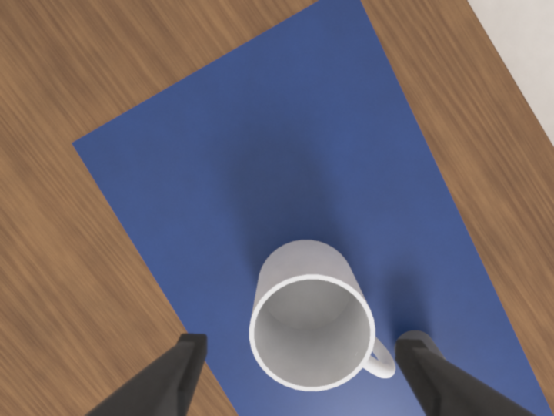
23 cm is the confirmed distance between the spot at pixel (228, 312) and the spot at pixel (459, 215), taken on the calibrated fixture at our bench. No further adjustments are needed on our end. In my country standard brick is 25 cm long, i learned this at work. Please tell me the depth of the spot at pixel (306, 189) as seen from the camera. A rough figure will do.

The depth is 36 cm.

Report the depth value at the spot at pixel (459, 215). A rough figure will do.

36 cm.

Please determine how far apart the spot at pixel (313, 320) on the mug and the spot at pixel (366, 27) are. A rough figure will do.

Straight line: 26 cm.

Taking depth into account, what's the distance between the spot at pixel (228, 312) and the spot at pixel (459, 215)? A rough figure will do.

From what you told me, 23 cm.

